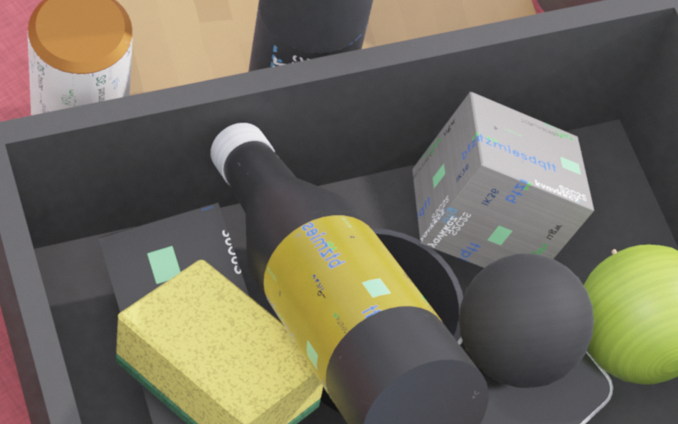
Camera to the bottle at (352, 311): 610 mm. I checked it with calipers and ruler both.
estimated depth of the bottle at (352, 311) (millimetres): 610
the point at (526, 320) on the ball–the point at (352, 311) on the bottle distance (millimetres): 87
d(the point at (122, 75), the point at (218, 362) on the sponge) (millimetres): 140
